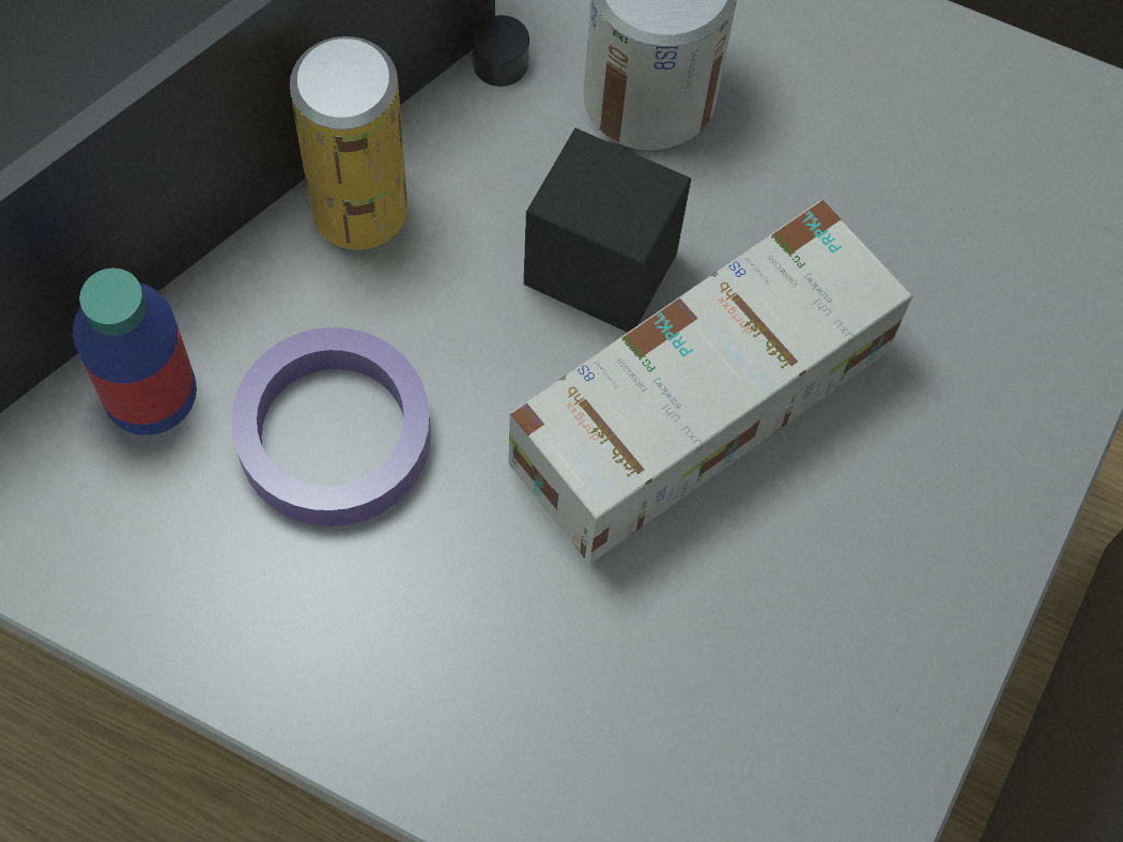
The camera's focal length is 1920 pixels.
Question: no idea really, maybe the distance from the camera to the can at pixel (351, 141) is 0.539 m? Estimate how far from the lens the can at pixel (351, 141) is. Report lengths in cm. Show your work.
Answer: Physical size ≈ 5.0 cm
Edges: (301, 148), (401, 138)
Size in the image = √((401 - 301)² + (148 - 138)²) = 100 px
Distance from the camera = focal length × physical size / size in the image = 1920 × 5.0 / 100 = 96.0 cm
